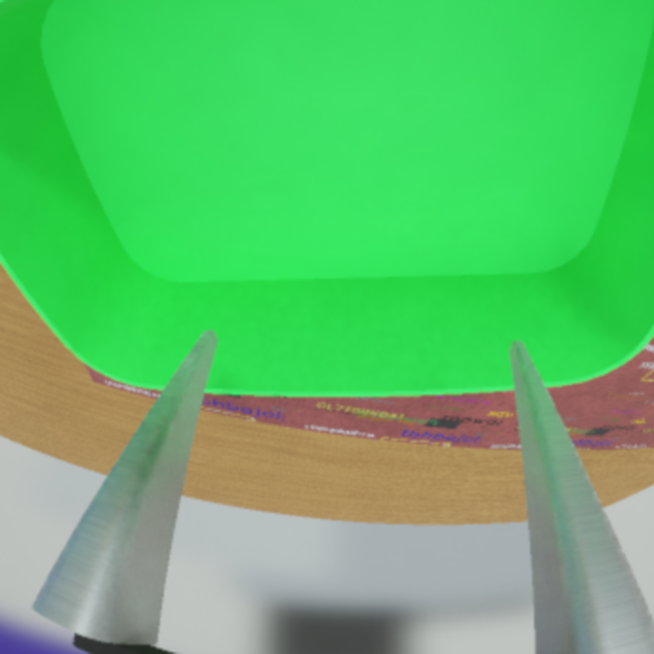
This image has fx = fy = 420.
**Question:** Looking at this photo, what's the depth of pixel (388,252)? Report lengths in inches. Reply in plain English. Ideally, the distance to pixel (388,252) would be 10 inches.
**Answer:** Somewhere near 9.7 inches.

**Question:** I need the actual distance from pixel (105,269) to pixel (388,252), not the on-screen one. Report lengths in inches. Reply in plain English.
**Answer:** Looks like 7.1 inches.

